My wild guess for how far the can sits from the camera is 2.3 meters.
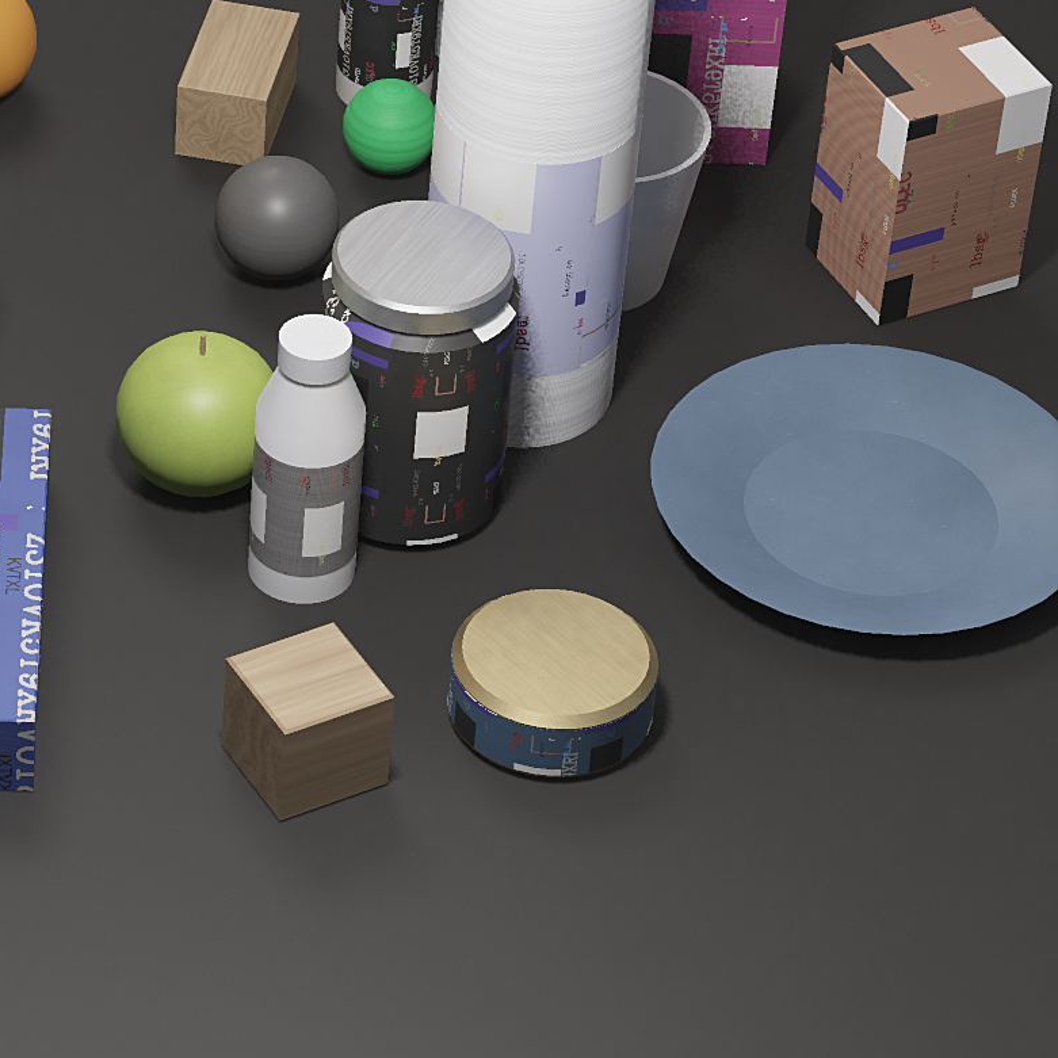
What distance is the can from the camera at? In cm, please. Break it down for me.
Real size ≈ 8.3 cm
Opposite edges: (450, 673), (654, 693)
Apparent size = √((654 − 450)² + (693 − 673)²) = 205 px
Focal length ≈ 5180 px
Depth = focal length × real size / apparent size = 5180 × 8.3 / 205 = 209.7 cm
